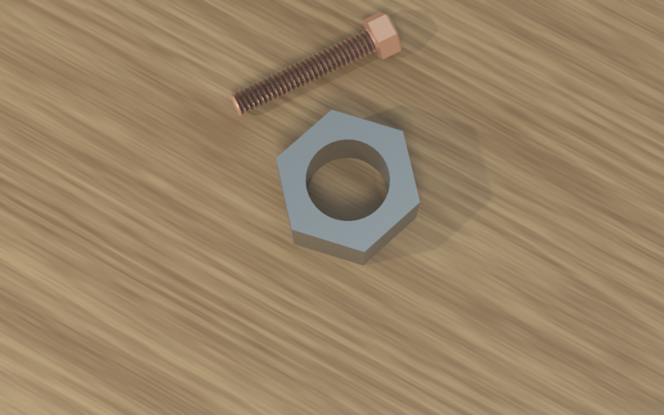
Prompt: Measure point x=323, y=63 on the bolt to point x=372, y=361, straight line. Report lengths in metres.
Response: The straight-line distance between point x=323, y=63 on the bolt and point x=372, y=361 is 0.093 metres.

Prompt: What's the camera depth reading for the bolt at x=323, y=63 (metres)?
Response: The z-distance from the camera to the bolt at x=323, y=63 is 0.447 metres.

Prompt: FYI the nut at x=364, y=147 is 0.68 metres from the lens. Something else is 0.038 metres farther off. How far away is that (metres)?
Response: Going by the figure you gave, it's 0.718 metres.

